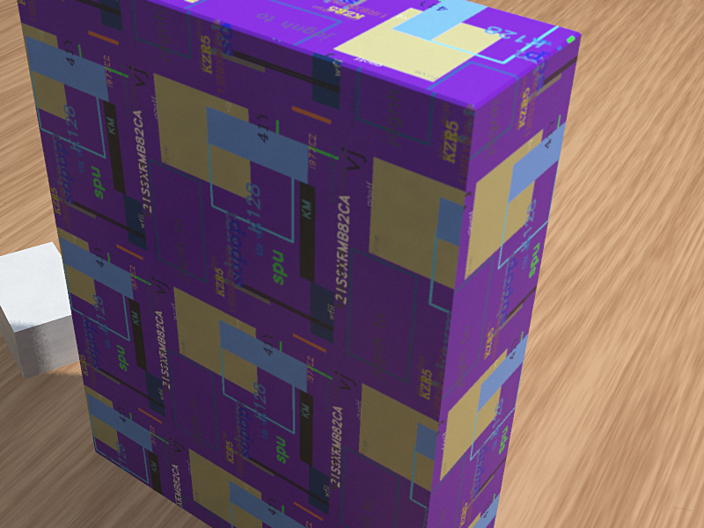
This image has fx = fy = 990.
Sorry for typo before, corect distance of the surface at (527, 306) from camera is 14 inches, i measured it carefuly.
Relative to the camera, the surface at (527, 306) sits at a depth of 14 inches.
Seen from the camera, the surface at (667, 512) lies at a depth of 18.4 inches.
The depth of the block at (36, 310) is 20.6 inches.
